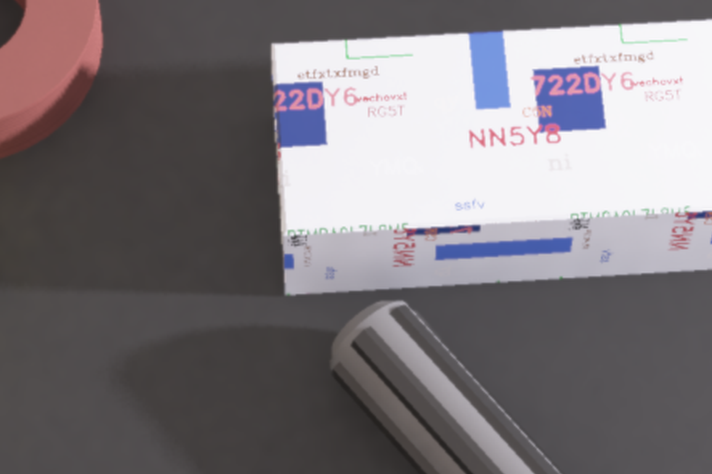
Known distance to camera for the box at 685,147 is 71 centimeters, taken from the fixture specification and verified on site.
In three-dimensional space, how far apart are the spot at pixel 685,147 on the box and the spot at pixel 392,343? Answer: 8 centimeters
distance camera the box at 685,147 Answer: 71 centimeters
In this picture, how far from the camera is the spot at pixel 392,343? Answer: 70 centimeters
